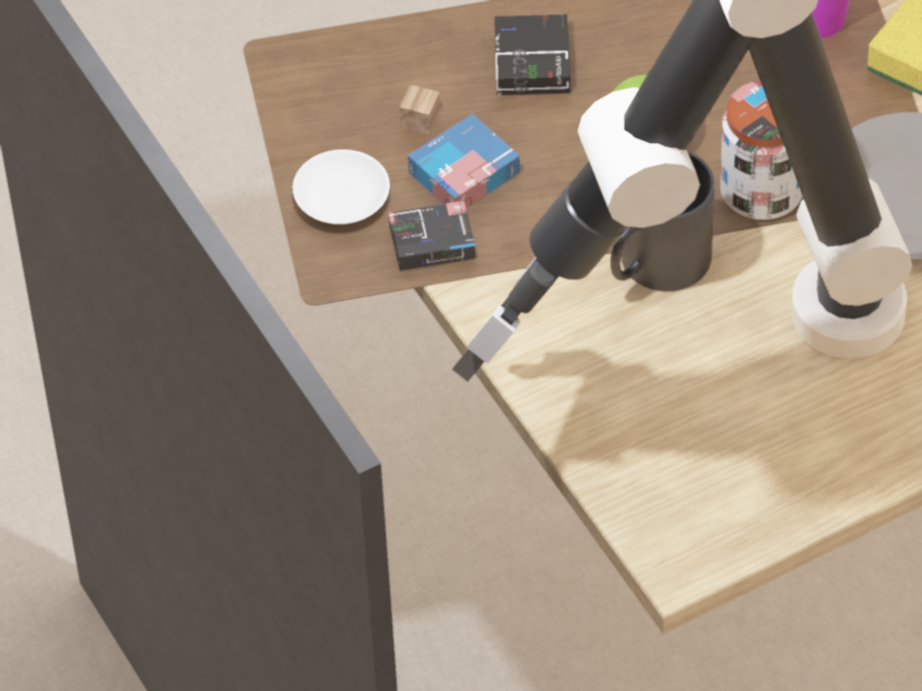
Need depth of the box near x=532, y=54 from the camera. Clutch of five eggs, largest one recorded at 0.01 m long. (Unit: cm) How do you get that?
True span ≈ 7.2 cm
Edges: (496, 55), (569, 53)
Apparent span = √((569 - 496)² + (55 - 53)²) = 73 px
Focal length ≈ 4010 px
Distance from the camera = focal length × true span / apparent span = 4010 × 7.2 / 73 = 395.5 cm
